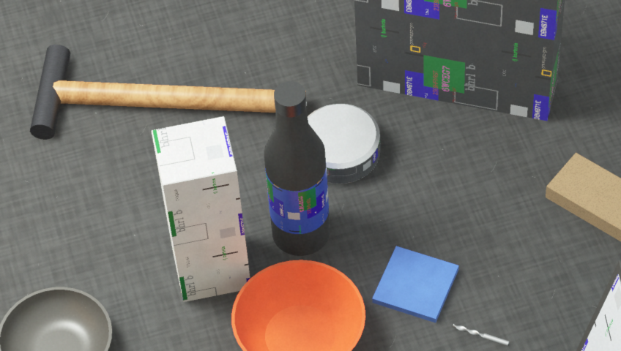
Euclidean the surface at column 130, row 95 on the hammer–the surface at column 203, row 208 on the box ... 29 cm.
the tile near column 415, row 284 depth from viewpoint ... 205 cm.
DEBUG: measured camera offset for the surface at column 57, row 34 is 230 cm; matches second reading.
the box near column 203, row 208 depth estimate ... 196 cm.
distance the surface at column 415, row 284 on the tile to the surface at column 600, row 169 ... 24 cm.
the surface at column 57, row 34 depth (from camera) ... 230 cm.
